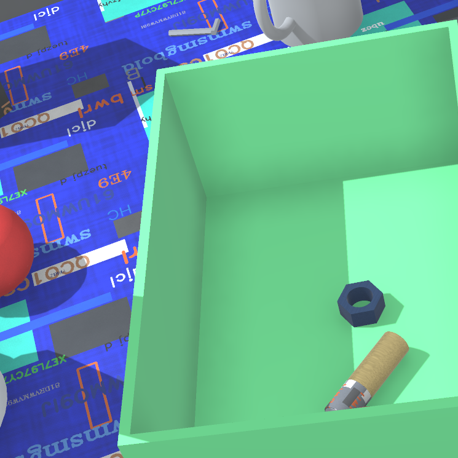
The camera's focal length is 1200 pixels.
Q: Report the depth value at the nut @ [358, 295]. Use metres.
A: The nut @ [358, 295] sits about 0.779 meters away.
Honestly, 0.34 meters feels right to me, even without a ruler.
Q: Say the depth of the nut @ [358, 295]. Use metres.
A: Roughly 0.779 meters.
